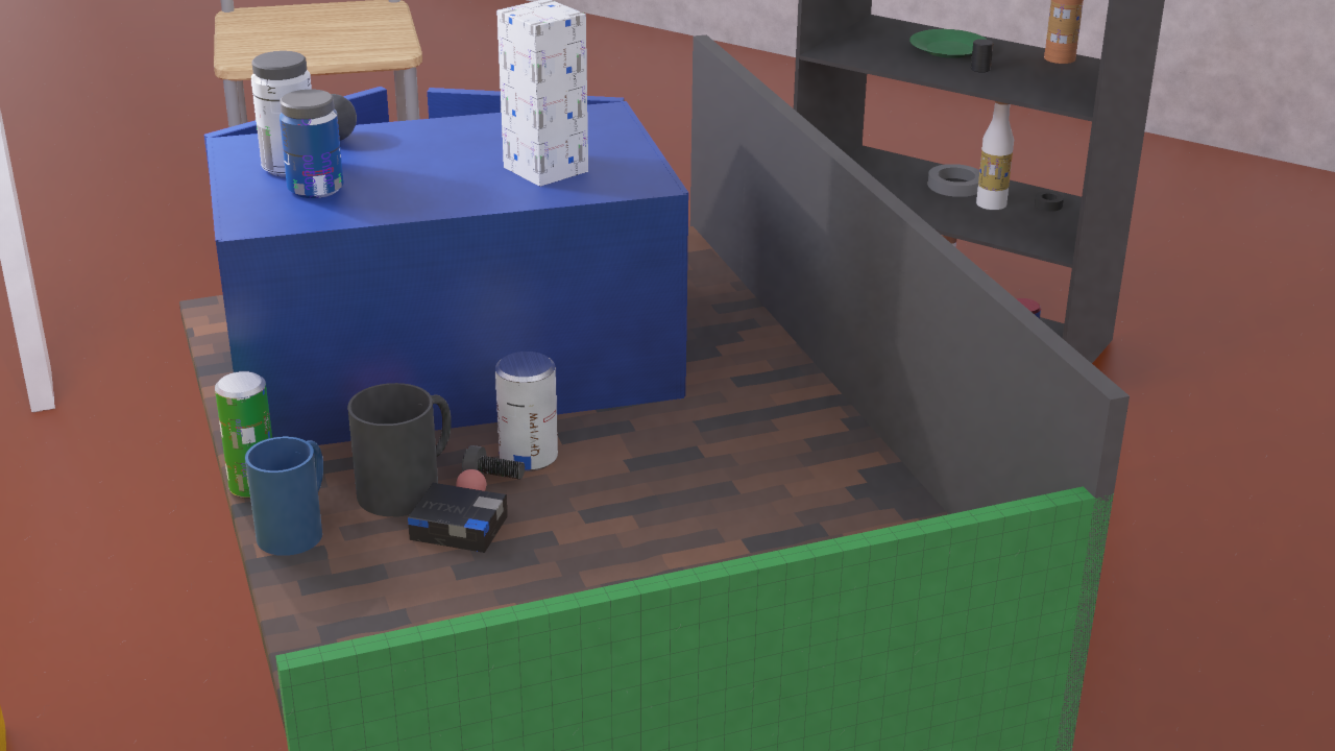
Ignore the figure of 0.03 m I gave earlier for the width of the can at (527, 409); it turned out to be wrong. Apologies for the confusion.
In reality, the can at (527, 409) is 0.06 m wide.
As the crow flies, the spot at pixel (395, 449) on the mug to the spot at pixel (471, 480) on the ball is 0.1 m.
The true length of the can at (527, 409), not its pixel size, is 0.13 m.
